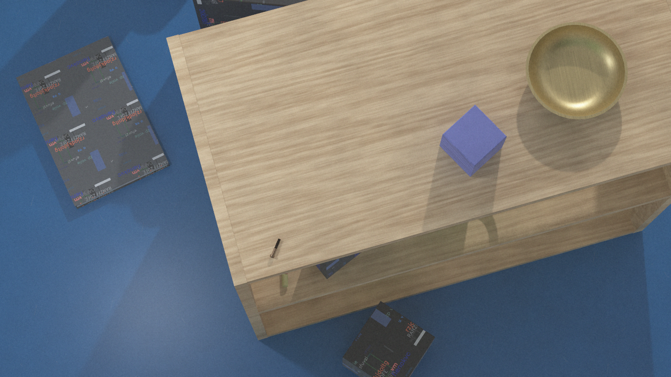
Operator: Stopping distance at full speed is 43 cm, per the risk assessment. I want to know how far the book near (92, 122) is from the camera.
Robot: roughly 187 cm
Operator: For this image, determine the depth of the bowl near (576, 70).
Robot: roughly 144 cm
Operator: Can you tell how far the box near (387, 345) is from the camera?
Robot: roughly 172 cm
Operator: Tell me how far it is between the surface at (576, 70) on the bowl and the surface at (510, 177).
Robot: roughly 13 cm
